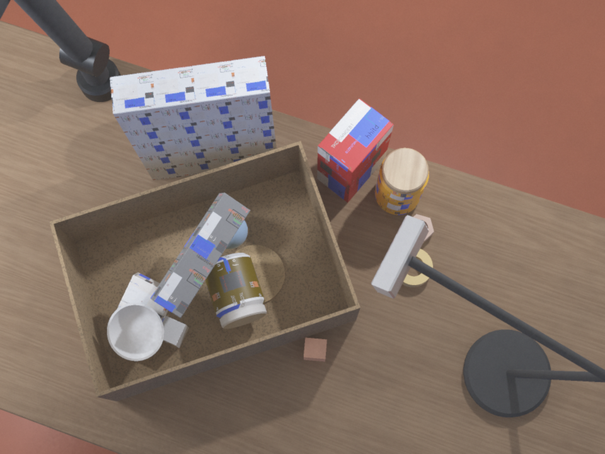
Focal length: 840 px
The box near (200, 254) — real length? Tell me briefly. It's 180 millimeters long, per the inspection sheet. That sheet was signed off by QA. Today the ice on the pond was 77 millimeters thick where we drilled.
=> The true length of the box near (200, 254), not its pixel size, is 180 millimeters.
